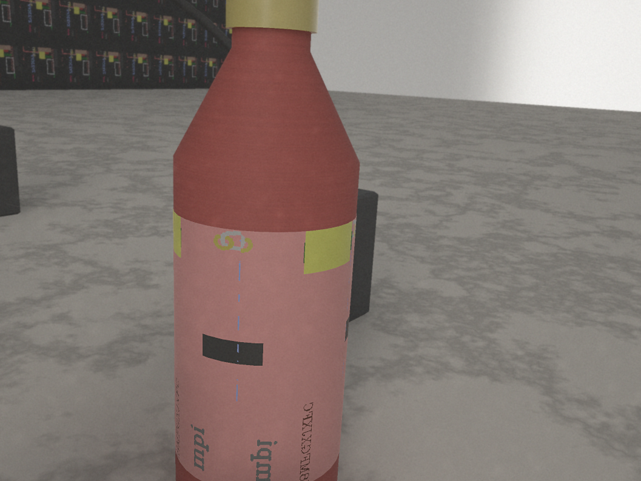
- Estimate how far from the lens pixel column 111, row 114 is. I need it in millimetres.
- 1791 millimeters
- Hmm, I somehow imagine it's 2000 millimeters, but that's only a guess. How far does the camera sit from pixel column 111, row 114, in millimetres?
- 1791 millimeters
